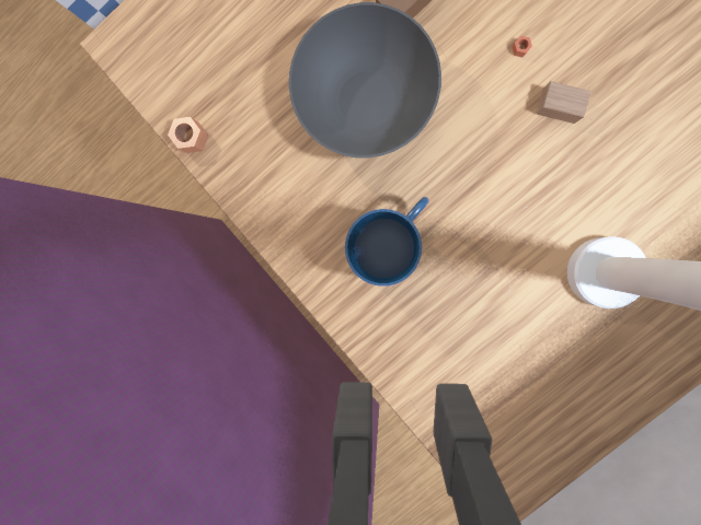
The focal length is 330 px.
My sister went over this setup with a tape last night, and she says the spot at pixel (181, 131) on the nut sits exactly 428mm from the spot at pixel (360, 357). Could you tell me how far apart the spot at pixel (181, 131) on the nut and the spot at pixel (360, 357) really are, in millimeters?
428
